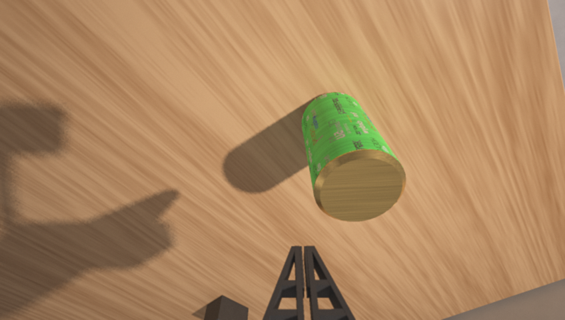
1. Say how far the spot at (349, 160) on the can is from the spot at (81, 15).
Roughly 260mm
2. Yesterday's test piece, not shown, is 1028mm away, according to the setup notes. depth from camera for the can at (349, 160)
Roughly 176mm
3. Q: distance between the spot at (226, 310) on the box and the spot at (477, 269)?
Roughly 425mm
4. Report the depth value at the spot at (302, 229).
Roughly 385mm
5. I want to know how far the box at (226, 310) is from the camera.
Roughly 457mm
